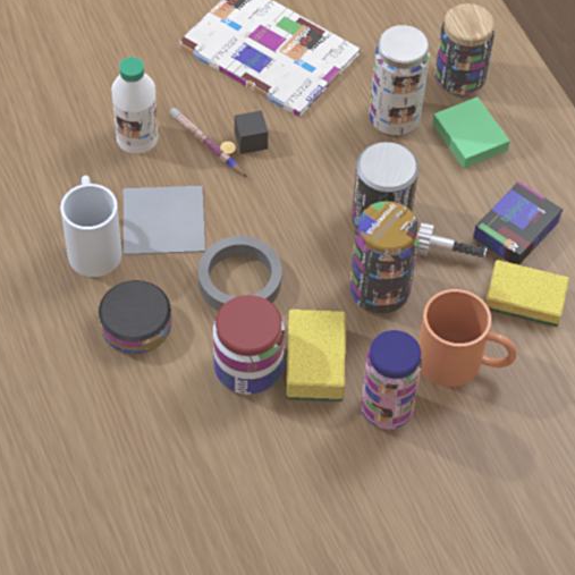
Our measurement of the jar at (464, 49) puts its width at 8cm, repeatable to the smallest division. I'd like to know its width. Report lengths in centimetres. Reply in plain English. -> The stated value is 8cm.
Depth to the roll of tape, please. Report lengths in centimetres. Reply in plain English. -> The depth is 246cm.
